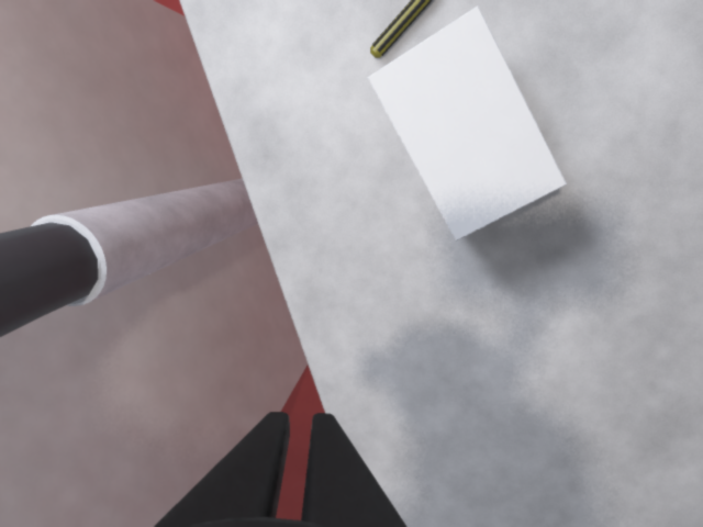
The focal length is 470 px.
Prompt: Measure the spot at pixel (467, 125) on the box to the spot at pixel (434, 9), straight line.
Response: 11.7cm.

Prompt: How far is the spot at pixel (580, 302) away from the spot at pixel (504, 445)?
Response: 15.2cm.

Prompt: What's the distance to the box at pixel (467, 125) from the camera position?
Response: 30.3cm.

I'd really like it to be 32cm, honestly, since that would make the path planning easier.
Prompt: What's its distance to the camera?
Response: 30.3cm.

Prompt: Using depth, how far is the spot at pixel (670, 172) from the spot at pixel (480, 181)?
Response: 16.4cm.

